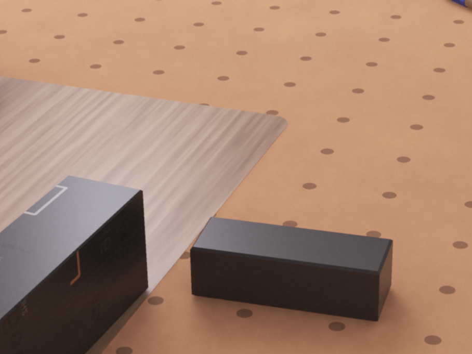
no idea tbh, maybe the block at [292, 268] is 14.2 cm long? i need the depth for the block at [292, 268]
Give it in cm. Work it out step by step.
Physical span ≈ 8.8 cm
Opposite edges: (190, 256), (391, 281)
Apparent span = √((391 − 190)² + (281 − 256)²) = 203 px
Focal length ≈ 1390 px
Distance = focal length × physical span / apparent span = 1390 × 8.8 / 203 = 60.3 cm
